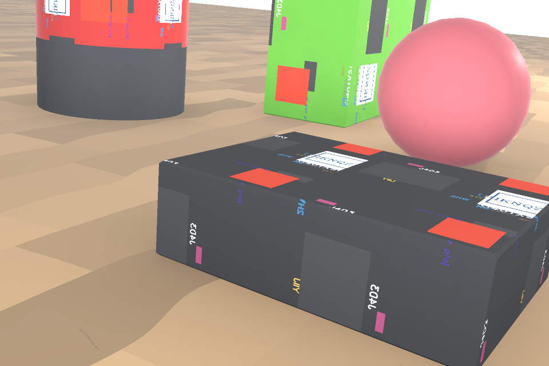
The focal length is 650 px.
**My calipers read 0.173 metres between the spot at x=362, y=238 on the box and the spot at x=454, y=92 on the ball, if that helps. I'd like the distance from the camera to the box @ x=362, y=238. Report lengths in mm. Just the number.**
165

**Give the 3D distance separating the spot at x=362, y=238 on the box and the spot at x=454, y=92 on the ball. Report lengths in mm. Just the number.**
173

